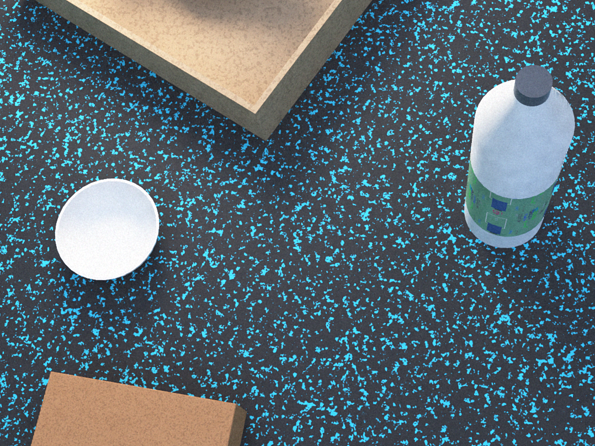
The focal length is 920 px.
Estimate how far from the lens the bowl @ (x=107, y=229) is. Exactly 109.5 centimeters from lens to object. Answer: 109.5 centimeters
